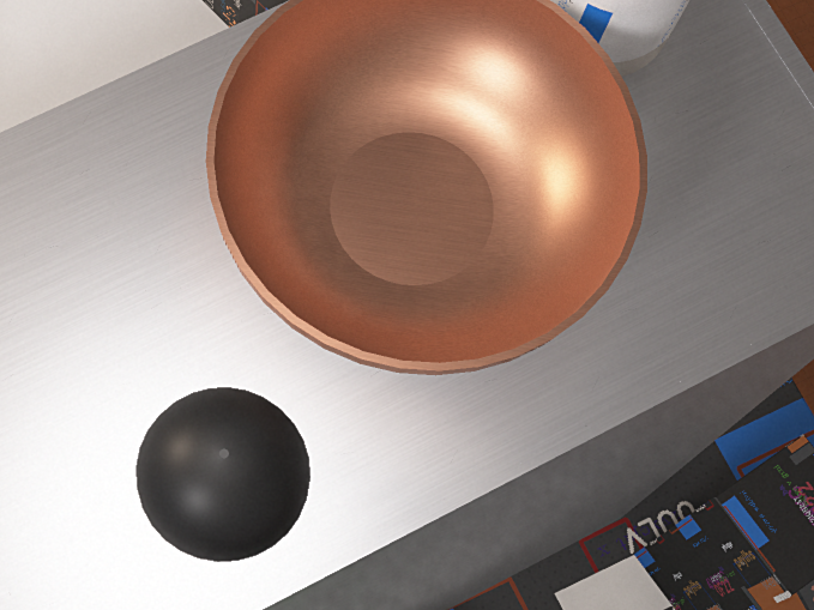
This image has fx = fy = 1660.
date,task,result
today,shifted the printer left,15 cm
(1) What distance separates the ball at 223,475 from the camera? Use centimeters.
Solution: 56.9 cm or so.
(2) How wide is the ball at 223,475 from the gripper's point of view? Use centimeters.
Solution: Approximately 6.1 cm.
